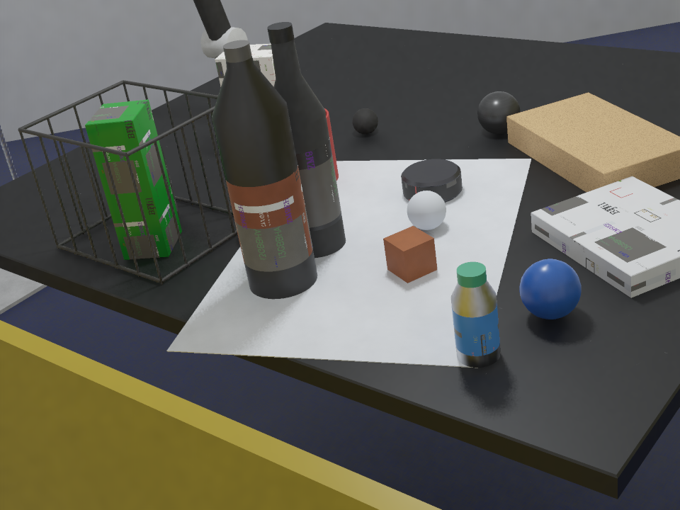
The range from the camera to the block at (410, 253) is 117 centimetres.
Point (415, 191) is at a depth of 135 centimetres.
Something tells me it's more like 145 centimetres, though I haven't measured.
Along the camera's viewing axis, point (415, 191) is 135 centimetres out.
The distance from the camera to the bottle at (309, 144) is 120 centimetres.
